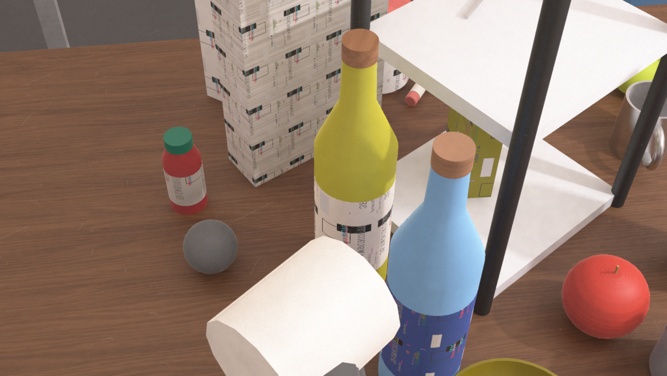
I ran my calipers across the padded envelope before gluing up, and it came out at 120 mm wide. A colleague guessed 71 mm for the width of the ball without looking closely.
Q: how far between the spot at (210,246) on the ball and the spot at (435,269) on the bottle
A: 289 mm
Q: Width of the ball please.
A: 55 mm
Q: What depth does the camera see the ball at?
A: 823 mm
